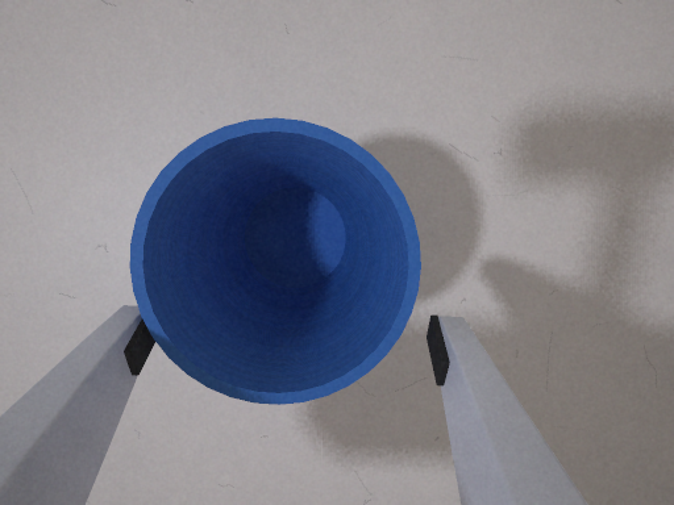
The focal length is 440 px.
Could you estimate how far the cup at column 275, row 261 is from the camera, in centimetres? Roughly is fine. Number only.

18

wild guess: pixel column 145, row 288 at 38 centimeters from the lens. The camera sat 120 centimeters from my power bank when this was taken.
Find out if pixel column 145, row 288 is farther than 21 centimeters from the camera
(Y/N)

N.

